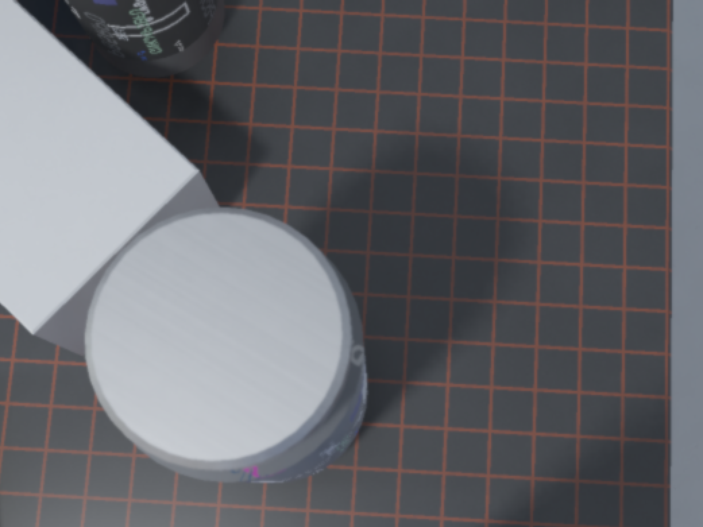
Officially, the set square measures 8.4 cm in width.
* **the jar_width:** 6.4 cm
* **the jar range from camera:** 20.9 cm
